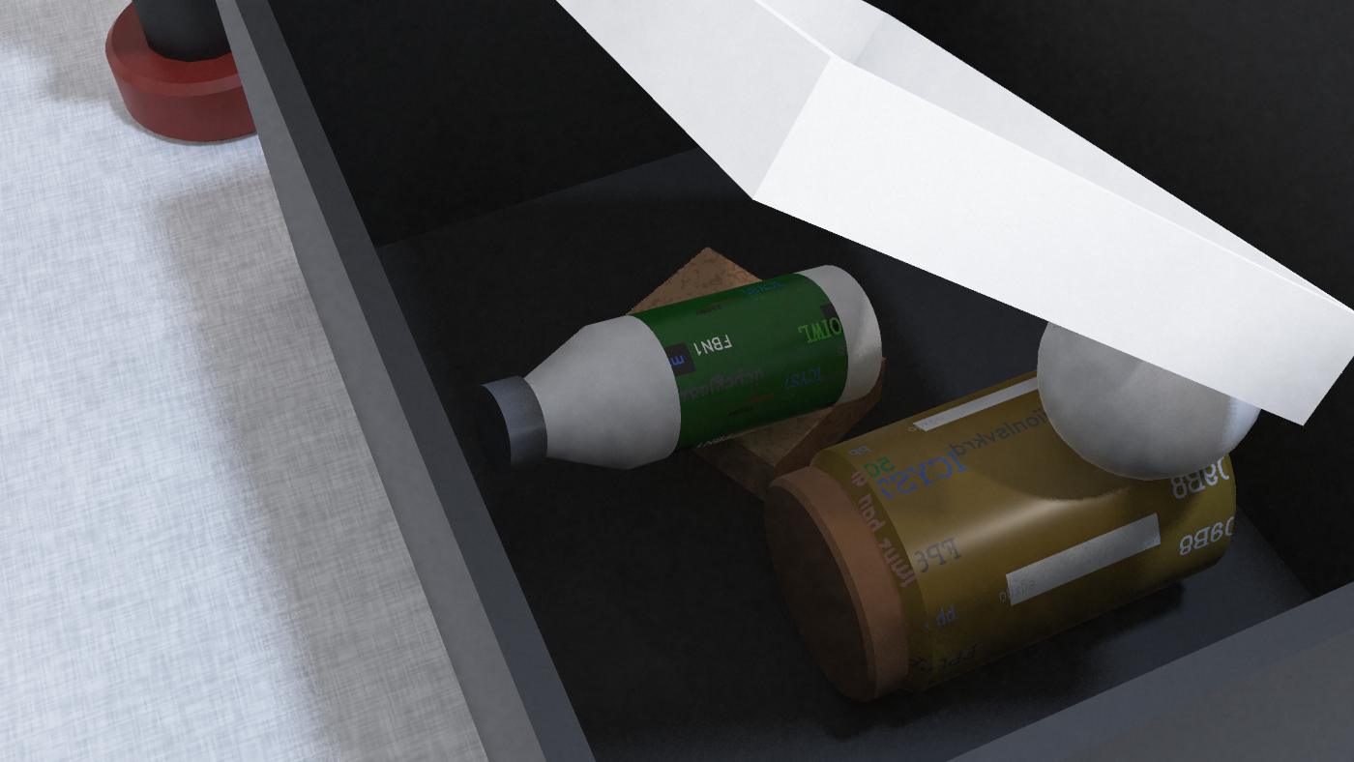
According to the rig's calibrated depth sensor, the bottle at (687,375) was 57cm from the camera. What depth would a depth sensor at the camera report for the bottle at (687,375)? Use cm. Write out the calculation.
Distance = 57.0 cm (as stated)
So the depth is 57.0 cm.
